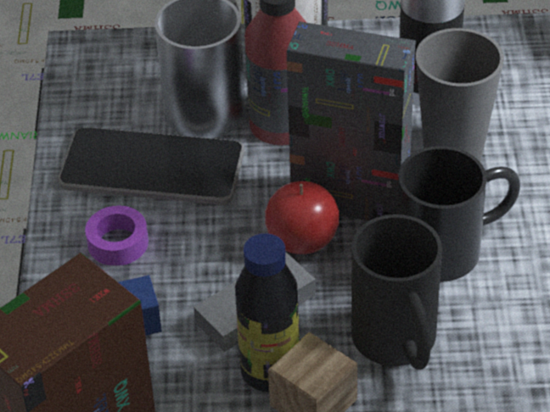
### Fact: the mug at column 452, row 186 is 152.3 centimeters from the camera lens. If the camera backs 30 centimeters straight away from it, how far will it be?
182.3 centimeters.

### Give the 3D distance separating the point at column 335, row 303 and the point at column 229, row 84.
25.9 centimeters.

